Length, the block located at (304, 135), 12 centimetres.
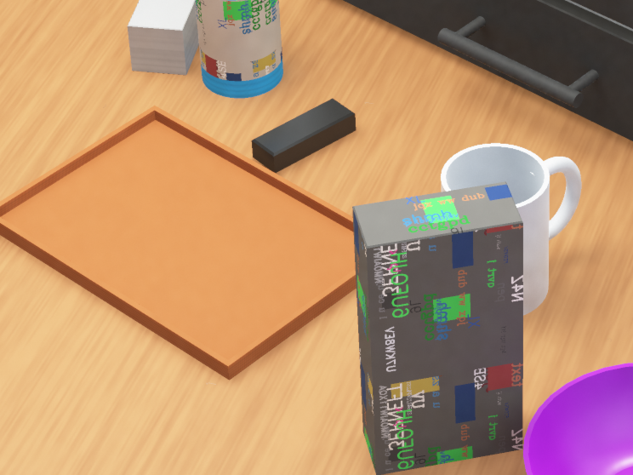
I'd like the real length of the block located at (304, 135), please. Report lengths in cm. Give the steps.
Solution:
True span = 12.0 cm (as stated)
No estimate is needed, so the answer is 12.0 cm.
